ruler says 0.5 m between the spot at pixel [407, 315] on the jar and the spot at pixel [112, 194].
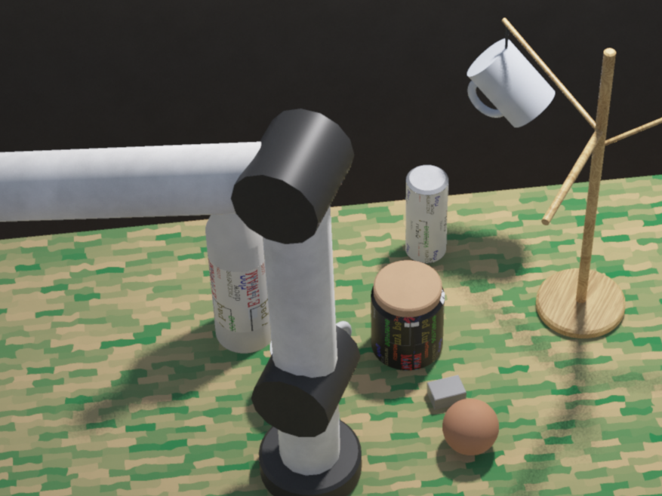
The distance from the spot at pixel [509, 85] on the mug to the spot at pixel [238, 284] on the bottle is 0.4 m.
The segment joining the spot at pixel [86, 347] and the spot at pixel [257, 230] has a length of 0.56 m.
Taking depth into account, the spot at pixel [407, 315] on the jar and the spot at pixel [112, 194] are 0.5 m apart.
